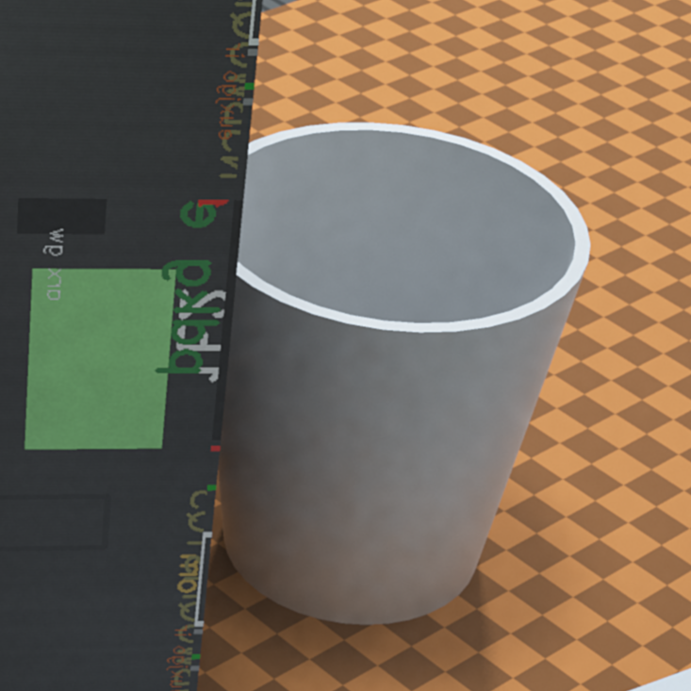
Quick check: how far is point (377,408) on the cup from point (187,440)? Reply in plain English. About 8.2 cm apart.
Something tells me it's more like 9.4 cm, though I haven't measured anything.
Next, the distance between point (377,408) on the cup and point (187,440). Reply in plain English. Roughly 8.2 cm.
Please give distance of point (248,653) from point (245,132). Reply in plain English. The distance is about 17 cm.
